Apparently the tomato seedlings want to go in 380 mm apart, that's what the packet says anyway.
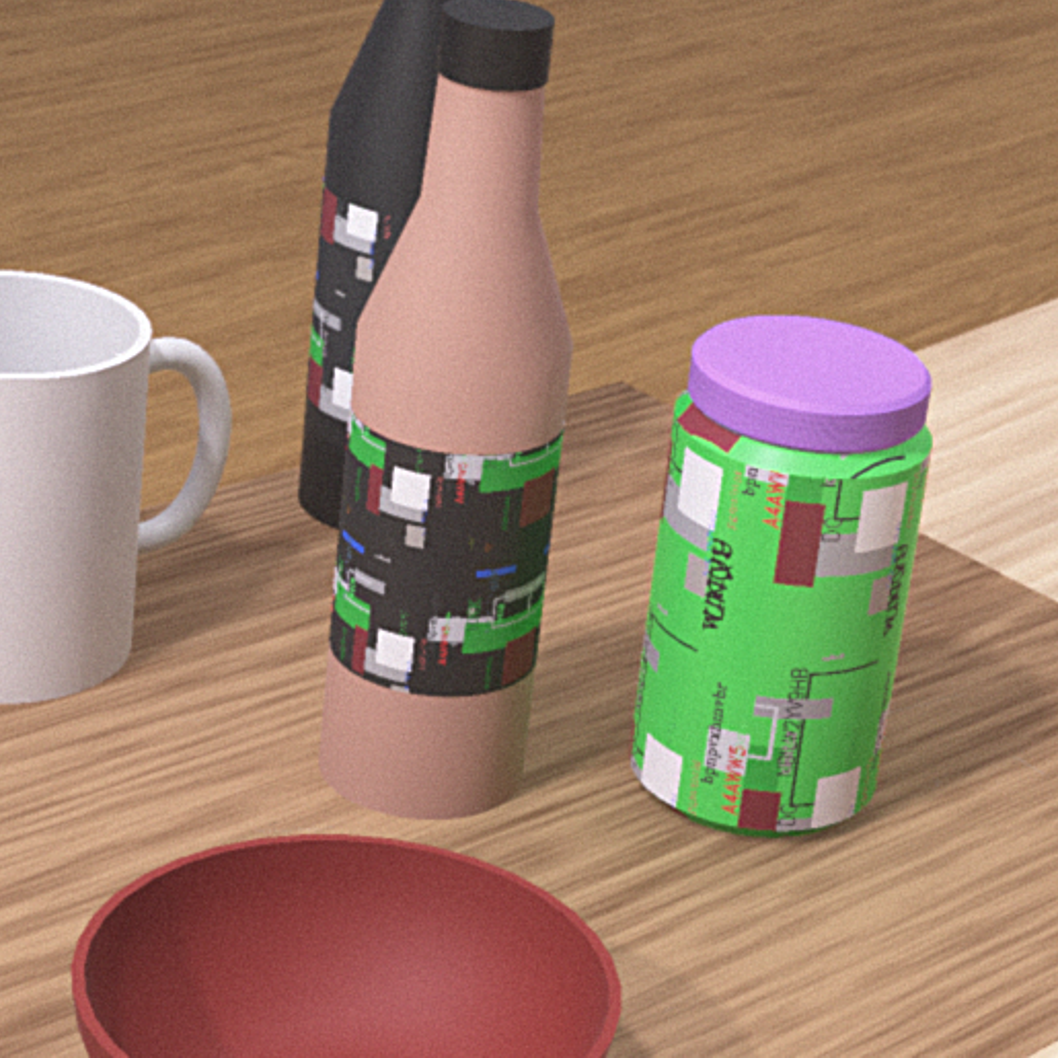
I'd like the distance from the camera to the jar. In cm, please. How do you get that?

Real size ≈ 15.1 cm
Edges: (745, 835), (818, 319)
Size in pixels = √((818 - 745)² + (835 - 319)²) = 521 px
Focal length ≈ 3260 px
Distance = focal length × real size / size in pixels = 3260 × 15.1 / 521 = 94.5 cm
